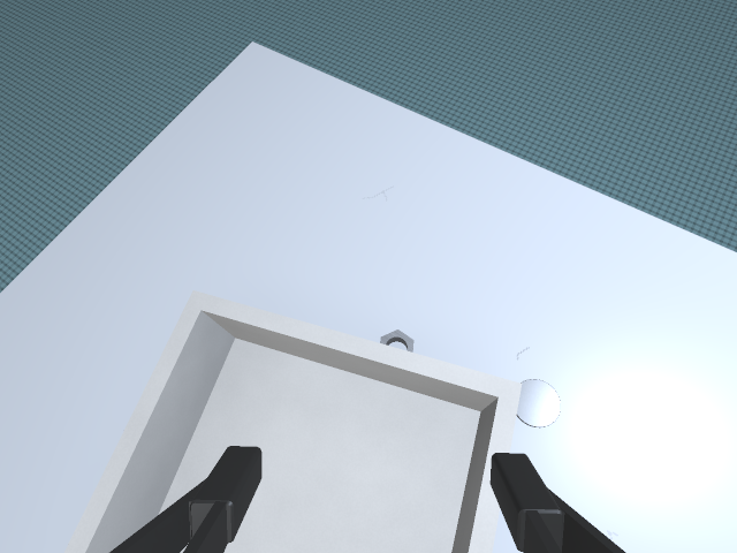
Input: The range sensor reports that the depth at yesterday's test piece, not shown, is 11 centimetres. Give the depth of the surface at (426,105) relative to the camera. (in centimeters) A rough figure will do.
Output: Approx. 133 centimetres
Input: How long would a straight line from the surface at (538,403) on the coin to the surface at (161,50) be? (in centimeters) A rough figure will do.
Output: Approx. 173 centimetres
